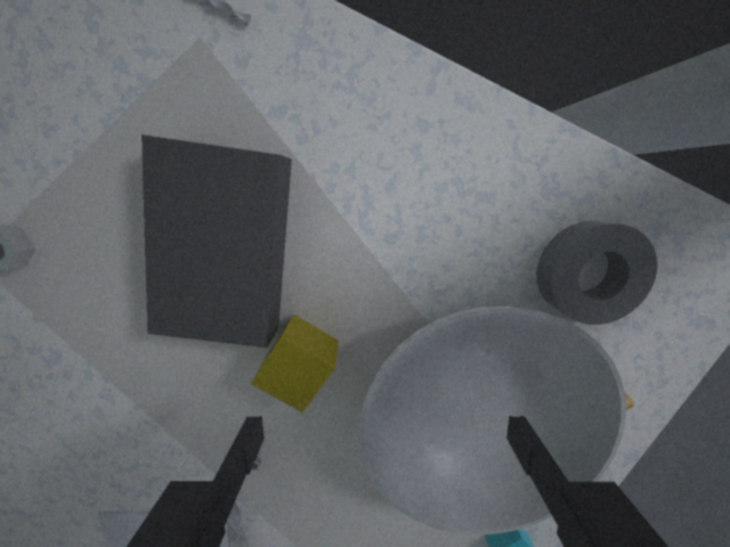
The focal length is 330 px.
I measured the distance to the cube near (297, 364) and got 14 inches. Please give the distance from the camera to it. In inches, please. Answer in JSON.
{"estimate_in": 14}
